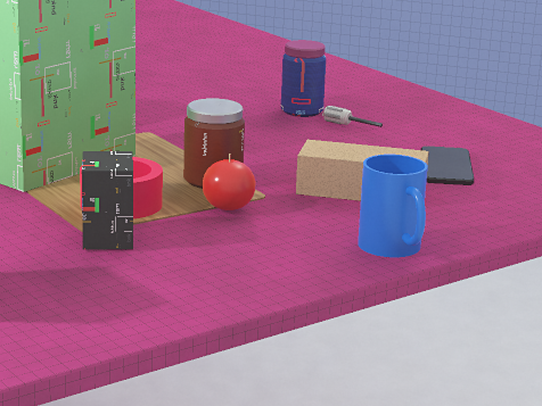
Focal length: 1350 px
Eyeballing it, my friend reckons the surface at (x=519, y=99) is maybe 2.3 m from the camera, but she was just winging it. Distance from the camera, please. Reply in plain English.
It's roughly 3.97 m from the lens.
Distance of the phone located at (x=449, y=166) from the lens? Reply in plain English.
Looks like 1.9 m.
